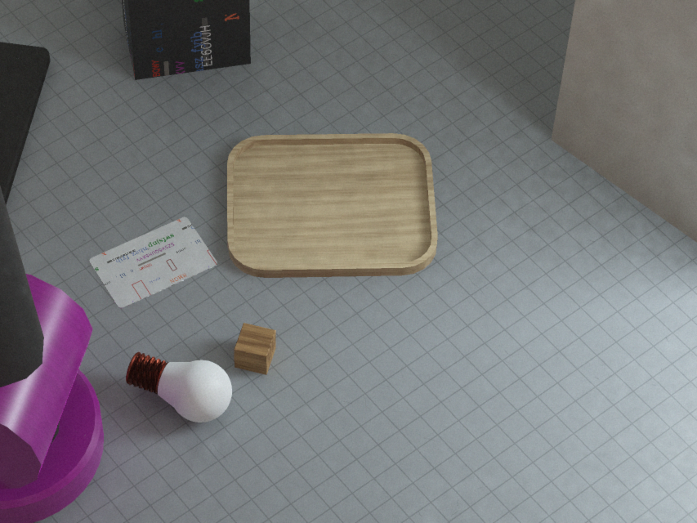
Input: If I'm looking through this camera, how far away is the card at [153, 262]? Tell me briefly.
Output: 1.55 m from the camera.
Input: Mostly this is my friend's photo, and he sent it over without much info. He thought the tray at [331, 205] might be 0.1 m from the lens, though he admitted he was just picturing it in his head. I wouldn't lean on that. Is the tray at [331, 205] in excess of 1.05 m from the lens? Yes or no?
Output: Yes
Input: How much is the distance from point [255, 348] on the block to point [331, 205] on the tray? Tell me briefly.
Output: Roughly 0.16 m.
